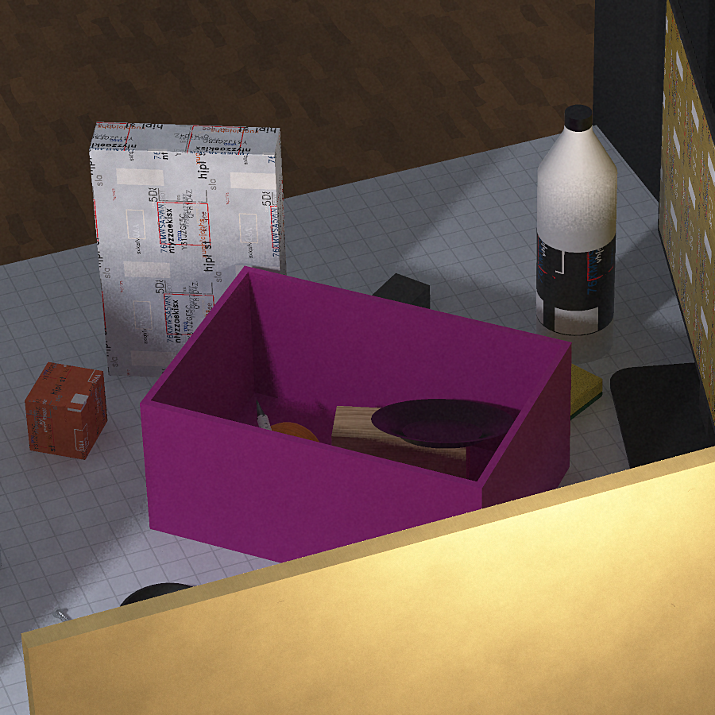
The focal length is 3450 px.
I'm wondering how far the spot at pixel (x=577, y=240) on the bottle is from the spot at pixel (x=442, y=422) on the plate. approximately 0.27 meters
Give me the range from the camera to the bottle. approximately 3.79 meters
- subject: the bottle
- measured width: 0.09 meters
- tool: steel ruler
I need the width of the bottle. 0.09 meters
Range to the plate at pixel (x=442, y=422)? approximately 3.85 meters
